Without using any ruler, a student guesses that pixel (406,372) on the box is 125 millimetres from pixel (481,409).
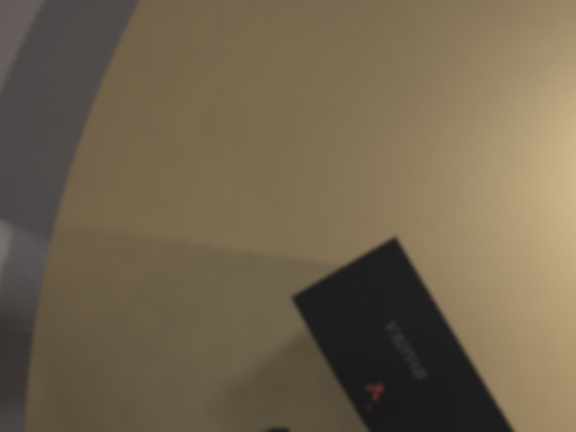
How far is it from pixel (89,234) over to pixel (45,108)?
381 millimetres
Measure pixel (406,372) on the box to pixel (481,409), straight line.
33 millimetres
